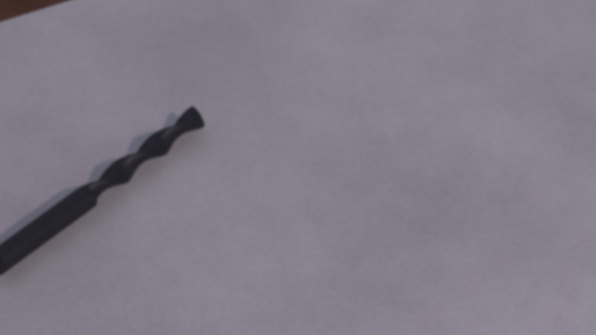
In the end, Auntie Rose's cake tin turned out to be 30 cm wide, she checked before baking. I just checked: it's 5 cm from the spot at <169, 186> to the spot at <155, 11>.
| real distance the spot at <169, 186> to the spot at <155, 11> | 5 cm |
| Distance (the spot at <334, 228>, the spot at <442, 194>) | 2 cm |
